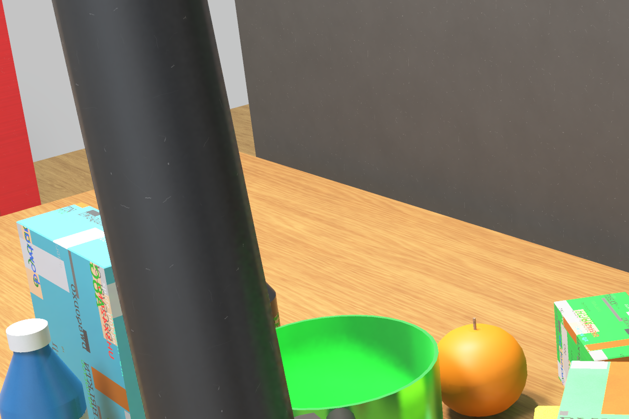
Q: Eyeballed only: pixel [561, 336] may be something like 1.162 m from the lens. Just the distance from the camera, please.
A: Roughly 1.112 m.
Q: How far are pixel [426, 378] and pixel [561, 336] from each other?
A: Roughly 0.188 m.
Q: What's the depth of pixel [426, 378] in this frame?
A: Roughly 0.974 m.
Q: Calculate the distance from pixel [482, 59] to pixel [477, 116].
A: Roughly 0.074 m.
